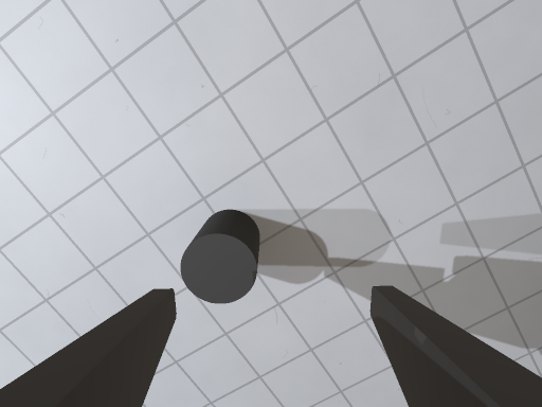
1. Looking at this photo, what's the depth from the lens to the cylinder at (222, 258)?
about 5.6 in
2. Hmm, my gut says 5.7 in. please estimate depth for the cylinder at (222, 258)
about 5.6 in
